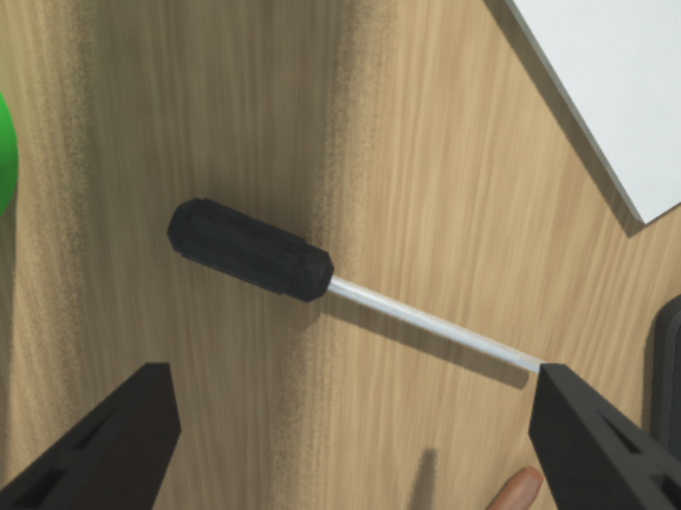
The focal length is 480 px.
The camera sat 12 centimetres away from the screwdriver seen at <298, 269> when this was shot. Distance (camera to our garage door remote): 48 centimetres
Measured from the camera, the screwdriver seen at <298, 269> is 12 centimetres away.
